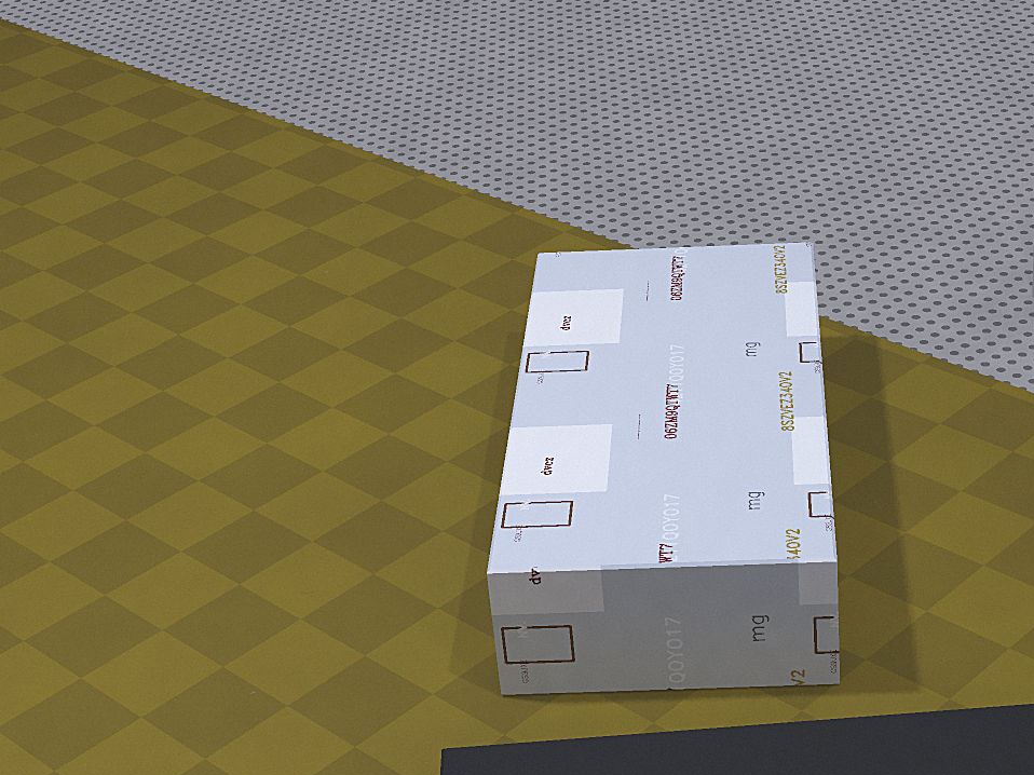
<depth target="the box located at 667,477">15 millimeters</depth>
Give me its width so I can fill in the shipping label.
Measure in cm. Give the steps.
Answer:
15 millimeters can't be right, so I'll go by the picture.
Depth ≈ 57.5 cm
Edge pixels: (503, 473), (829, 463)
Apparent span = √((829 − 503)² + (473 − 463)²) = 326 px
Focal length ≈ 2210 px
Real span = depth × apparent span / focal length = 57.5 × 326 / 2210 = 8.5 cm
